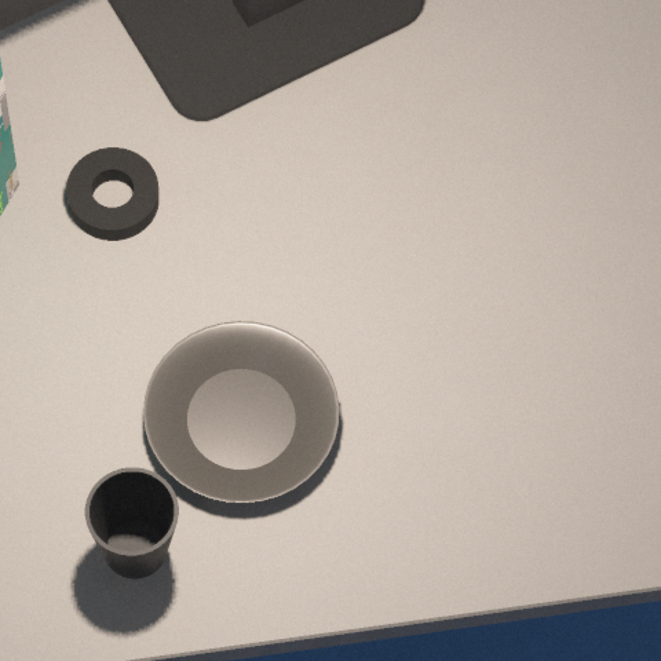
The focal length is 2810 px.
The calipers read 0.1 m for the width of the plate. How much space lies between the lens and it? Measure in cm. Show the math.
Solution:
Real size ~ 10.0 cm (given)
Edge pixels: (143, 411), (338, 411)
Size in pixels = 338 - 143 = 195 px
Distance from the camera = focal length * real size / size in pixels = 2810 * 10.0 / 195 = 144.1 cm
